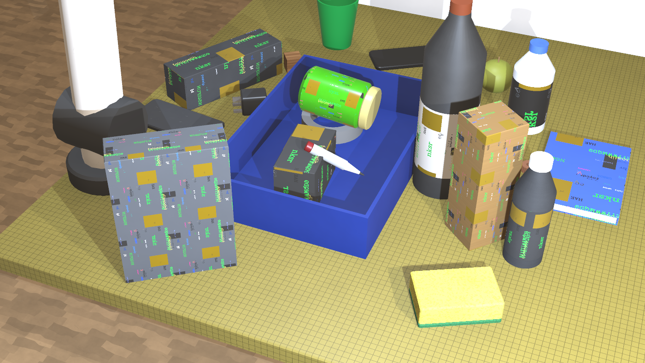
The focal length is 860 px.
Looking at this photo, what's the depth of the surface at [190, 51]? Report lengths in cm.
354
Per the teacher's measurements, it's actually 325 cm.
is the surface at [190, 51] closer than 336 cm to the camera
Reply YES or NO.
YES
